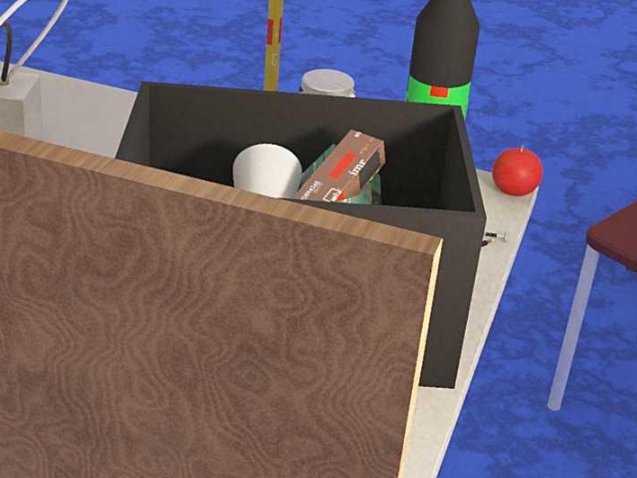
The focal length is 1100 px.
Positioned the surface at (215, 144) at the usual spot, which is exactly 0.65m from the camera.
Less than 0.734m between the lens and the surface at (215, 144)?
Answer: Yes
